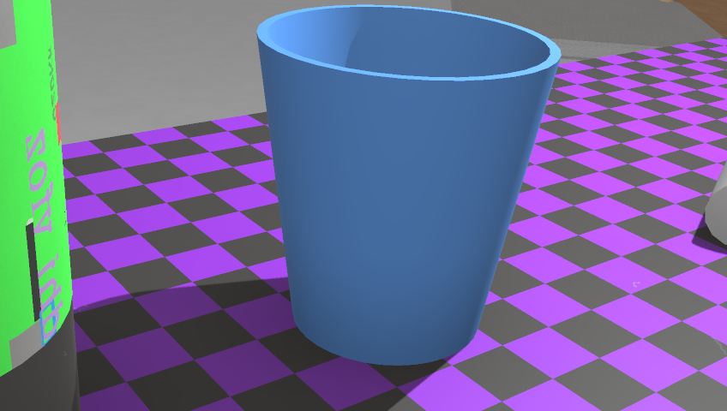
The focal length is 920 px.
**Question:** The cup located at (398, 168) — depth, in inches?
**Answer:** 9 in.

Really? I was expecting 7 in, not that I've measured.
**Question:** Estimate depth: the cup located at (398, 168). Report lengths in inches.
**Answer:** 9 in.

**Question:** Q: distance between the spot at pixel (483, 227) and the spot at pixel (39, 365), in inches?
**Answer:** 5 in.

